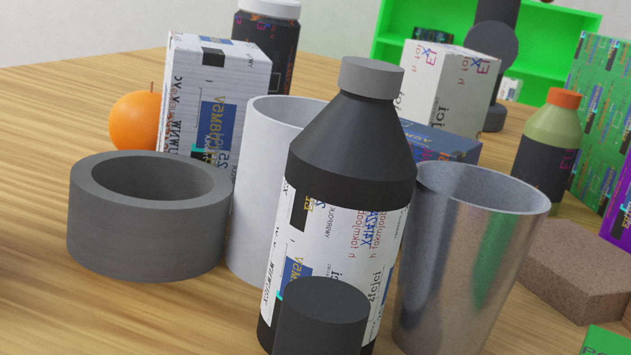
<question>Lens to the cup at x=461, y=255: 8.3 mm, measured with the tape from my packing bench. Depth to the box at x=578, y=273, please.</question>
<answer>437 mm</answer>
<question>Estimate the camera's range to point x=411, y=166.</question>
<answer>302 mm</answer>
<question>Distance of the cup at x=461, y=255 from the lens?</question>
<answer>Roughly 314 mm. The 8.3 mm figure must have the wrong number or unit.</answer>
